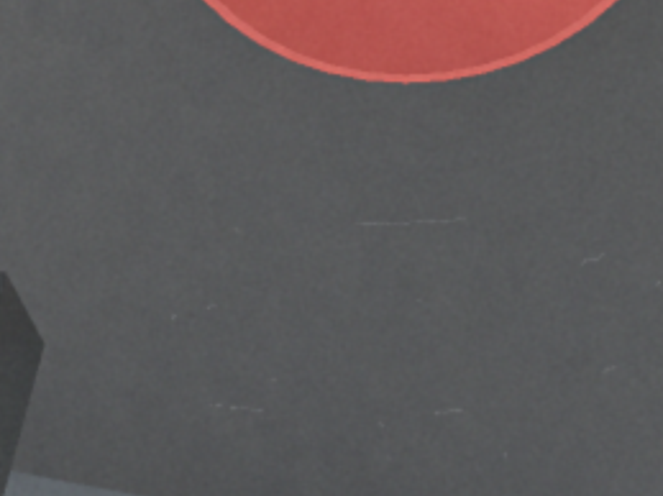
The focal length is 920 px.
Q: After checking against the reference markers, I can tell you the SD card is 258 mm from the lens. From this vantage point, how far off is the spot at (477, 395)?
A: 485 mm.
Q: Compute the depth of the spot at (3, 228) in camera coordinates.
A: 372 mm.
